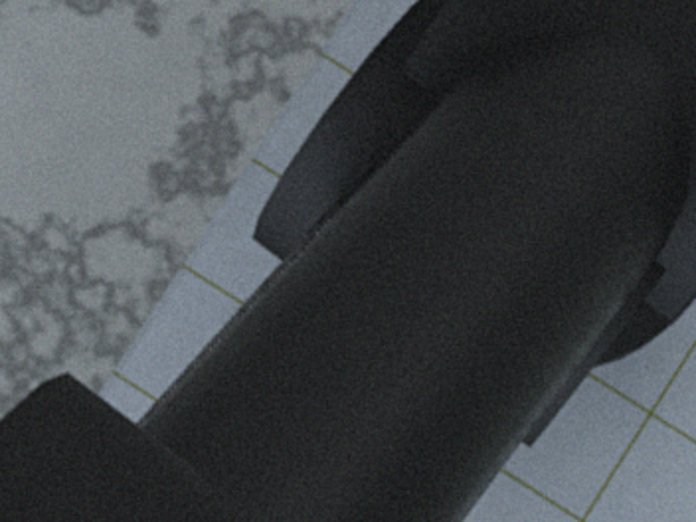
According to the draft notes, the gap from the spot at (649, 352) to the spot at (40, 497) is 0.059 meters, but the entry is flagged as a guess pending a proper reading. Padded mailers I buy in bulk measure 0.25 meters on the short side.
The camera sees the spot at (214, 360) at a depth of 0.332 meters.
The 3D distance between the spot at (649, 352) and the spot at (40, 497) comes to 0.334 meters.
